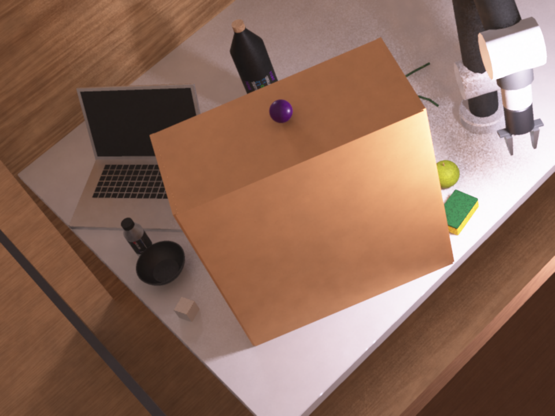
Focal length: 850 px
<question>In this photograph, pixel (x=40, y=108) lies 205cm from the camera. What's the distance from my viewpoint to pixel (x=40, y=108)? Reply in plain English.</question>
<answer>205cm, as you mentioned.</answer>
